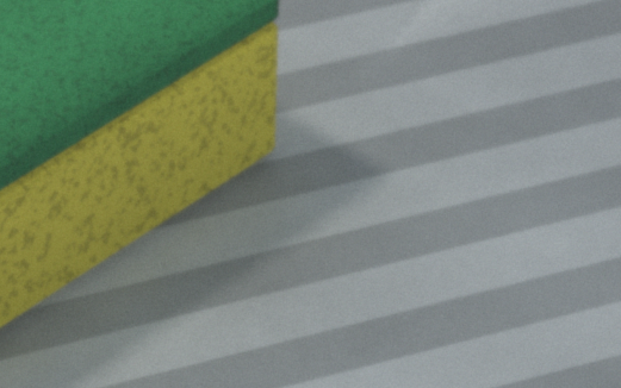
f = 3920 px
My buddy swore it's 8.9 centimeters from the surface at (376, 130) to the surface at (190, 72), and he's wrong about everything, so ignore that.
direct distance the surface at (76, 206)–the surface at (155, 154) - 1.7 centimeters
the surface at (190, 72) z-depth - 57.6 centimeters
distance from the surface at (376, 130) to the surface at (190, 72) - 4.5 centimeters
